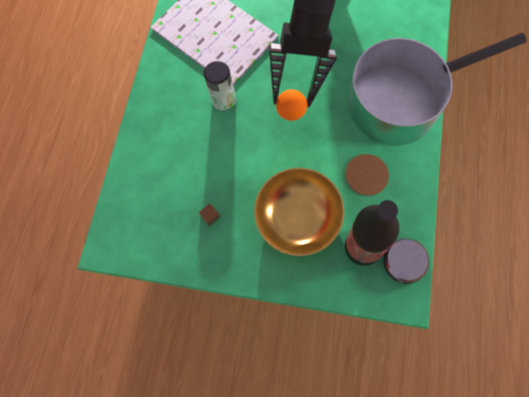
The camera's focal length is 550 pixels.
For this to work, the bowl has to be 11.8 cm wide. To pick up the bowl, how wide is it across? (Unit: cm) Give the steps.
Depth ≈ 108.6 cm
Edges: (268, 180), (330, 242)
Size in pixels = √((330 − 268)² + (242 − 180)²) = 88 px
True size = depth × size in pixels ÷ focal length = 108.6 × 88 ÷ 550 = 17.4 cm
